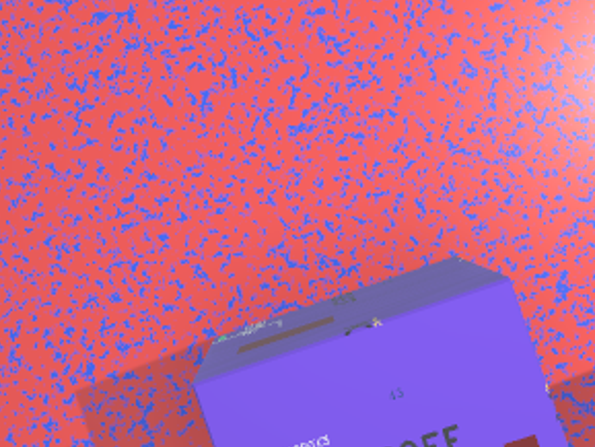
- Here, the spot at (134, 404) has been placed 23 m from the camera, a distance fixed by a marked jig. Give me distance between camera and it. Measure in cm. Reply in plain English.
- I think there's been a mix-up: it looks like 23.1 centimeters, not 23 m.
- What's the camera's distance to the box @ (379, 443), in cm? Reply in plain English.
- 17.5 centimeters, roughly.
